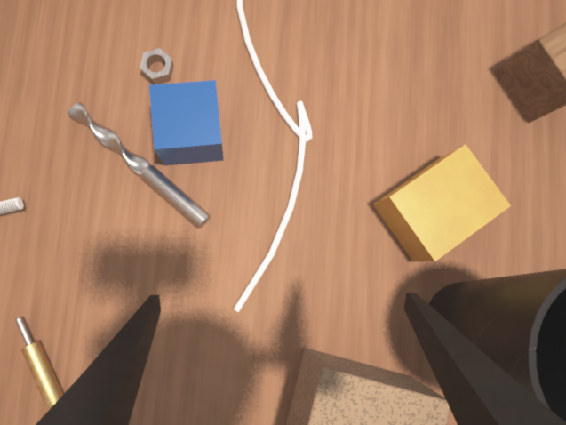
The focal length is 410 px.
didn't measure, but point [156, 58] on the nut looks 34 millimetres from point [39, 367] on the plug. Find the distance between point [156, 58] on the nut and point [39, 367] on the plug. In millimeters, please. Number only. 209
